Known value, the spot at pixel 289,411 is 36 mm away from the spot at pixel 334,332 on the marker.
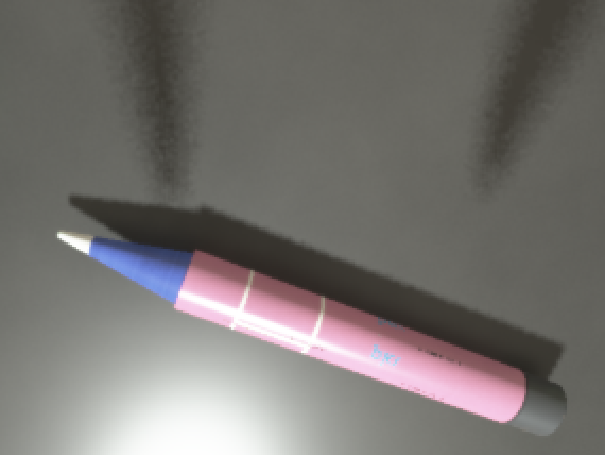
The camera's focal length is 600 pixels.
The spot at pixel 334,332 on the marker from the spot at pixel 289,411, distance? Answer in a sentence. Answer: Measured point to point, the spot at pixel 334,332 on the marker and the spot at pixel 289,411 are 36 mm apart.
